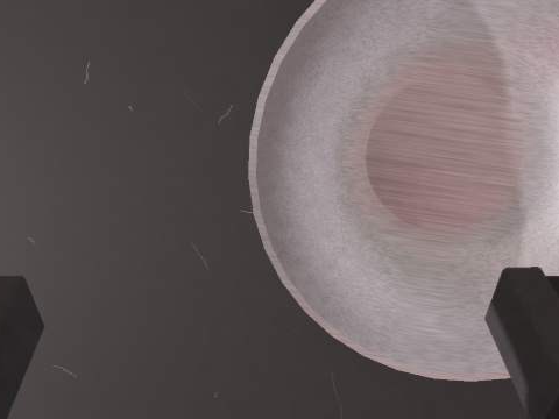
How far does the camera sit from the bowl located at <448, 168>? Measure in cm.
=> 25
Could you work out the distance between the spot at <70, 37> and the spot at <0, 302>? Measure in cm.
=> 19
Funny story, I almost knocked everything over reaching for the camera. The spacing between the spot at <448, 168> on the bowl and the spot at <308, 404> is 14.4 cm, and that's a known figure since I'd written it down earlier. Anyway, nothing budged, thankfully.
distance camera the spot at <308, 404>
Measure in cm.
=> 28.1
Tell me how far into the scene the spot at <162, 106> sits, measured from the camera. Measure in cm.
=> 25.3
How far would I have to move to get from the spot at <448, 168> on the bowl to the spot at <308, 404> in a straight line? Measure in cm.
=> 14.4
